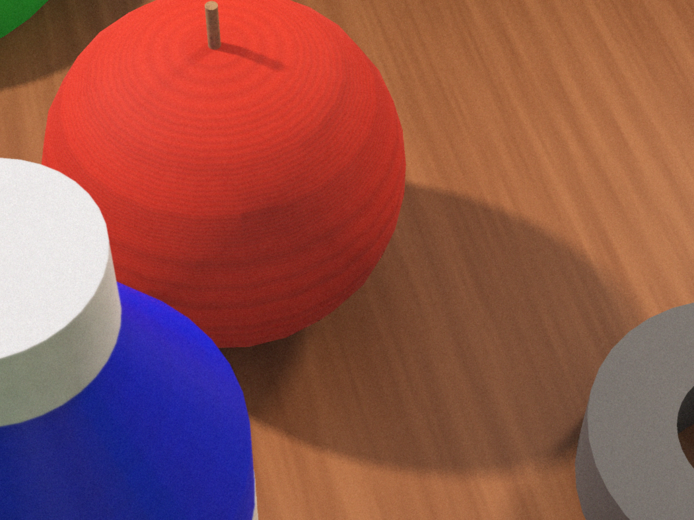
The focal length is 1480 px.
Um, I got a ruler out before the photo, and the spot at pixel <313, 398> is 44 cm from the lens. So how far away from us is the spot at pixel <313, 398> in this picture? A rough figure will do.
44 cm
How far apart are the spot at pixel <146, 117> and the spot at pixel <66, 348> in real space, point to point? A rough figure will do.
about 17 cm
